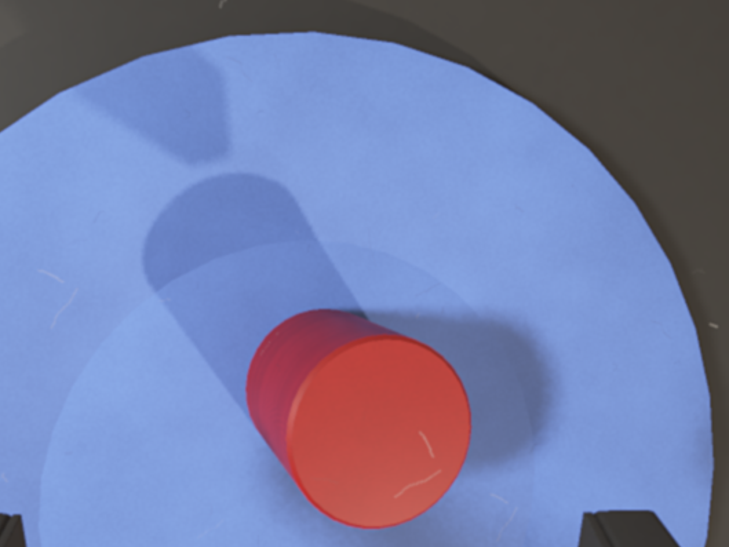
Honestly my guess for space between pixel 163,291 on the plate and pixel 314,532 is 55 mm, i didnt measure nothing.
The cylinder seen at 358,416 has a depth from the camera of 155 mm.
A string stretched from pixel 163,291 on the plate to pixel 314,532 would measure 76 mm.
